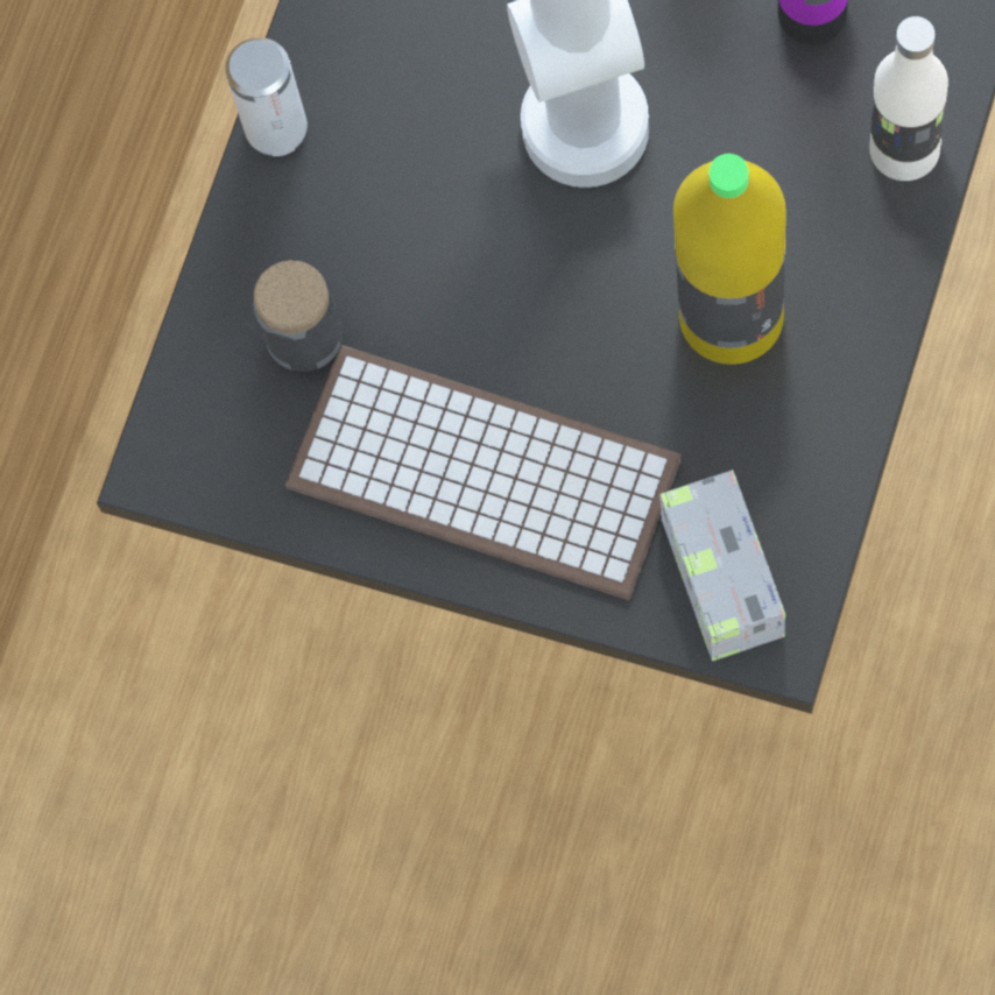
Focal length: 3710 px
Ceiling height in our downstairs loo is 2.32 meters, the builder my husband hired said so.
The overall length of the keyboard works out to 0.3 meters.
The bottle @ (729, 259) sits 2.88 meters from the camera.
